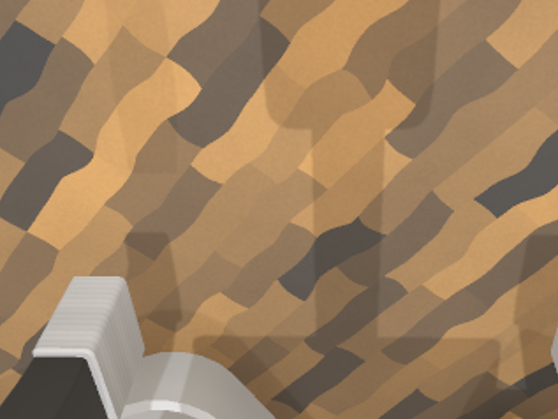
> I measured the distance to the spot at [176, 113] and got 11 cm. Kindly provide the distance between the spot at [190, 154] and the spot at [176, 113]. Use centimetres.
0.9 centimeters
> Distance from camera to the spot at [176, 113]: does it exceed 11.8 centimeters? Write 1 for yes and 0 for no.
0
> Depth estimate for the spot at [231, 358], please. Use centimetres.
14.6 centimeters from the camera.
